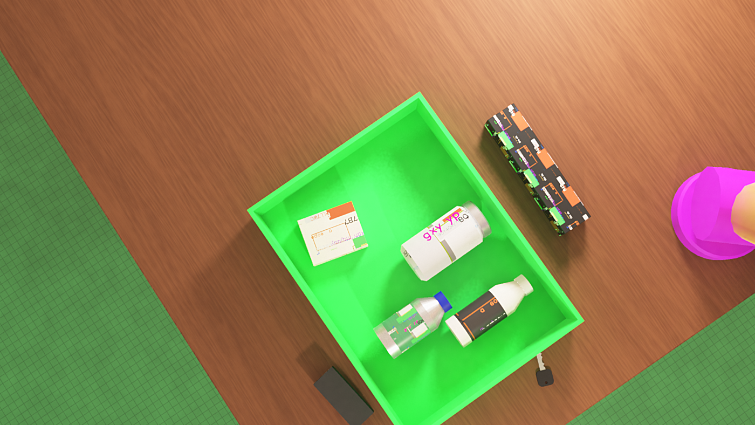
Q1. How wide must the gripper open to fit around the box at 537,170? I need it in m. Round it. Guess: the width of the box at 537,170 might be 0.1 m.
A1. About 0.05 m.

